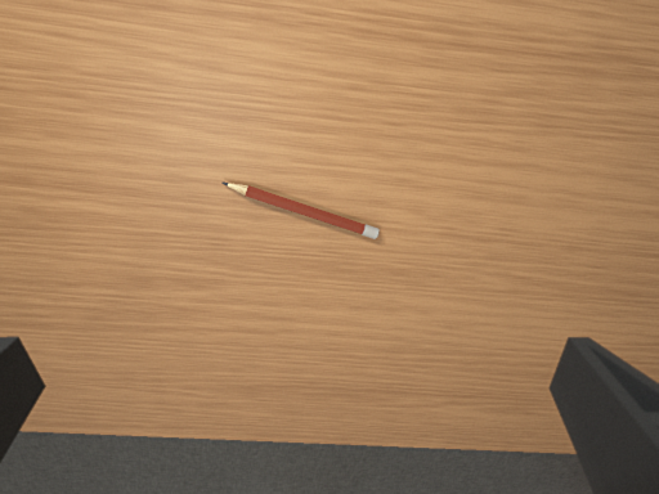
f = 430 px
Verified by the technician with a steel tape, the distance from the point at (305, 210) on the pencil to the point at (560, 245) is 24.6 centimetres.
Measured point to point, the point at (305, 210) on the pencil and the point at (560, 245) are 24.6 centimetres apart.
